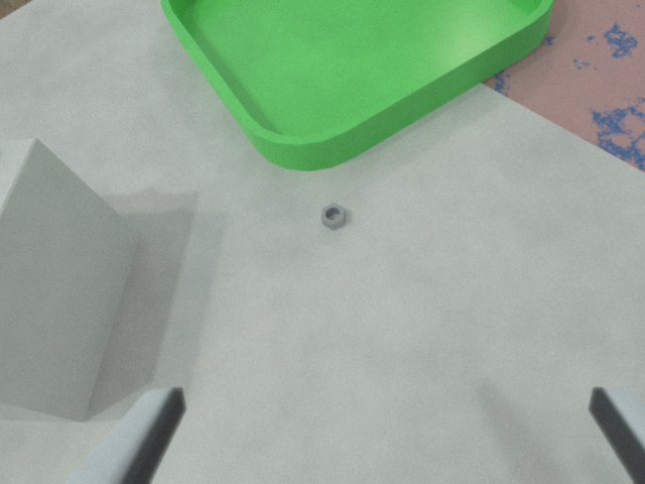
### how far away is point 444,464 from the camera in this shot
0.209 meters.

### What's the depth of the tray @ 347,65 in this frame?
0.337 meters.

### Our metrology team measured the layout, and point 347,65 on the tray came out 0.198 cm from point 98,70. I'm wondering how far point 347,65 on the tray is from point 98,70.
That 0.198 cm doesn't fit this picture. I'd estimate 0.198 meters.

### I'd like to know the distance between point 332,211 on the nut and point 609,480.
0.186 meters.

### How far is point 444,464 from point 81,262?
0.2 meters.

